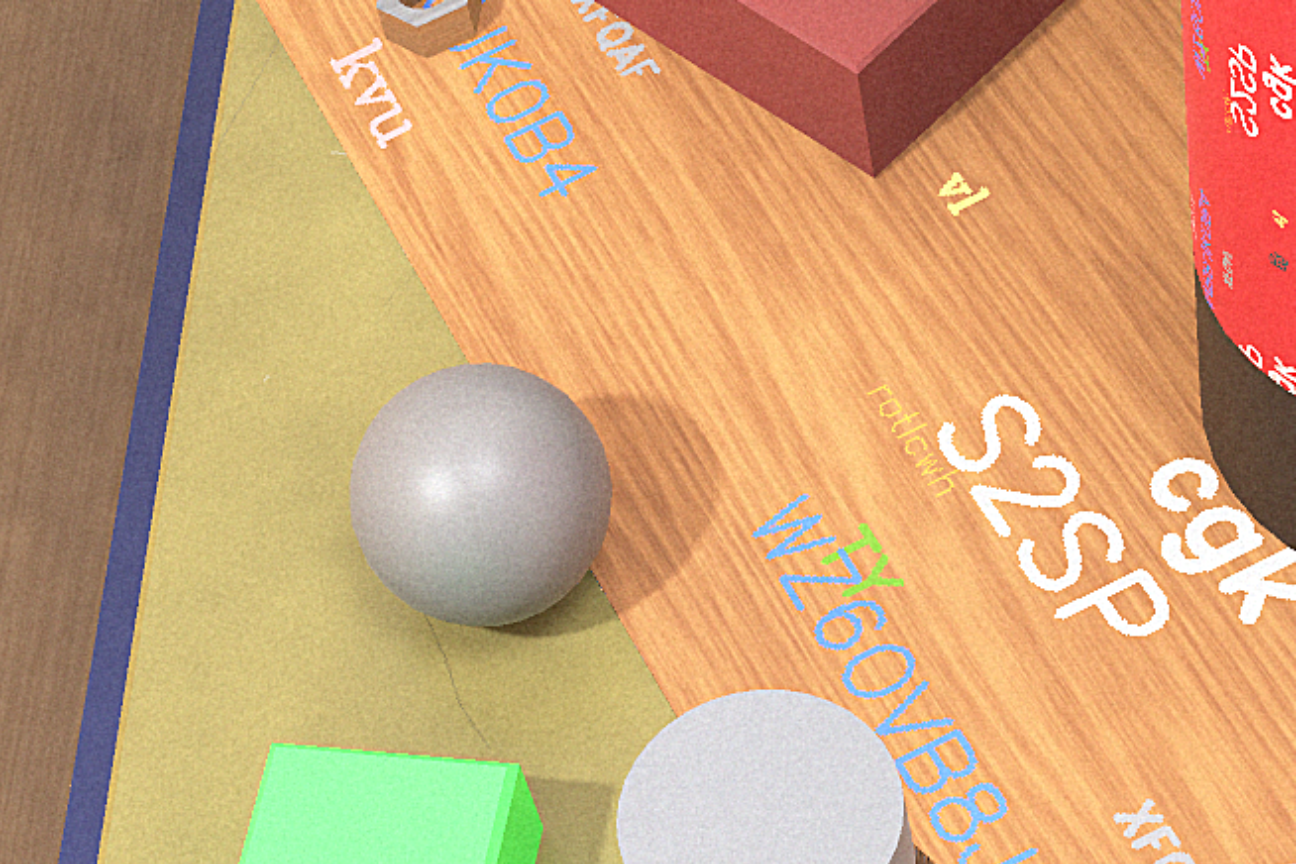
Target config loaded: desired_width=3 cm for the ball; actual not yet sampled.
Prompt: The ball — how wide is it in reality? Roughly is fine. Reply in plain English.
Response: Measured across, the ball comes to 4 cm.

